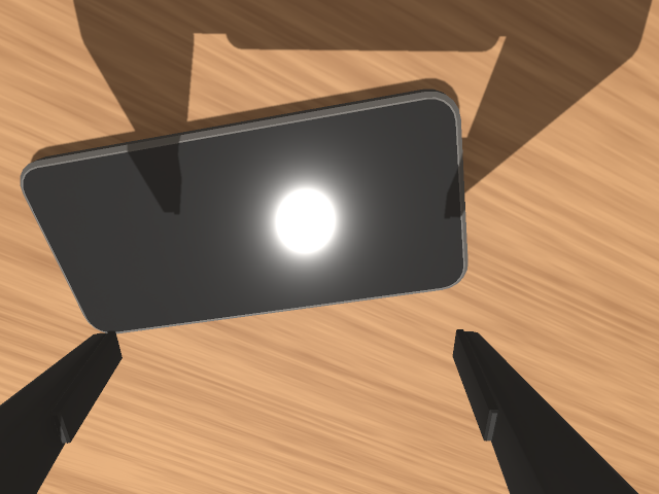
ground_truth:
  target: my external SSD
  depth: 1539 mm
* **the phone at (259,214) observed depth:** 153 mm.
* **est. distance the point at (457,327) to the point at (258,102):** 112 mm.
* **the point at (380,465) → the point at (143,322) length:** 129 mm.
